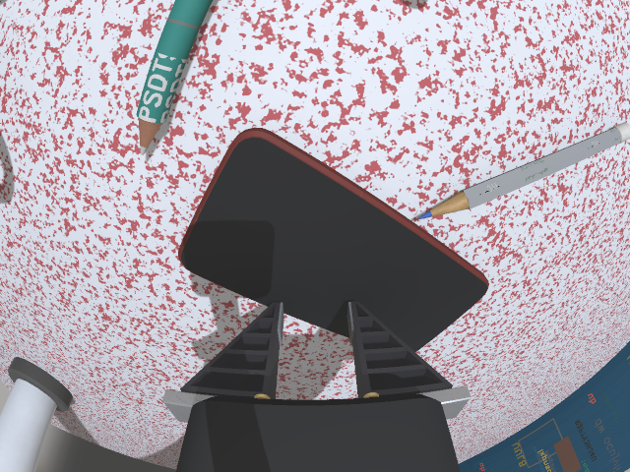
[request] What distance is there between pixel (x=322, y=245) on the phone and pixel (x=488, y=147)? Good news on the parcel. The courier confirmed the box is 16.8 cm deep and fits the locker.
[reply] 8.5 cm
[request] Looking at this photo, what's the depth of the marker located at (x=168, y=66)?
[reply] 8 cm
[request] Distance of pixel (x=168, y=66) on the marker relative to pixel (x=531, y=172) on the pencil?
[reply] 15.1 cm
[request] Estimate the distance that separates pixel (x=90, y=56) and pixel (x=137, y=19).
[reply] 2.6 cm
